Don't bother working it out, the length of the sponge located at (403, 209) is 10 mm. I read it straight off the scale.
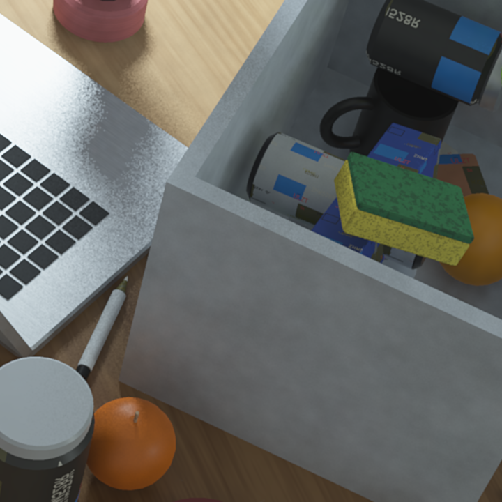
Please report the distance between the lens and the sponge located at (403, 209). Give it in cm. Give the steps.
10 mm can't be right, so I'll go by the picture.
True span ≈ 9.5 cm
Endpoints: (335, 188), (472, 232)
Span in the image = √((472 − 335)² + (232 − 188)²) = 144 px
Focal length ≈ 1740 px
Depth = focal length × true span ÷ span in the image = 1740 × 9.5 ÷ 144 = 114.8 cm
